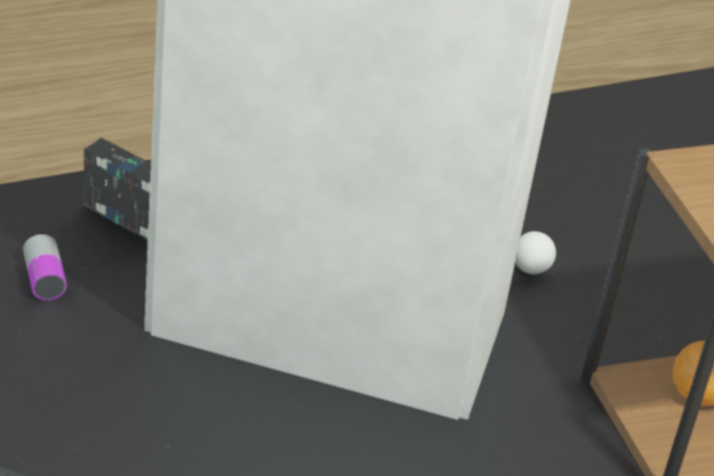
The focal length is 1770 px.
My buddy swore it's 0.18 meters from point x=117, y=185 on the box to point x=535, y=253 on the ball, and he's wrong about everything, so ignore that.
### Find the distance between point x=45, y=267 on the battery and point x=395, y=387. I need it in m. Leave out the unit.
0.36

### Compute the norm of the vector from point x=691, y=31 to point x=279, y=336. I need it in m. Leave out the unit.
2.59

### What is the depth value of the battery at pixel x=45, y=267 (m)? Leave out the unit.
1.7

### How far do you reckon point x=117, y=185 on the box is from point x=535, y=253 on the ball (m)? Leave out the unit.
0.43

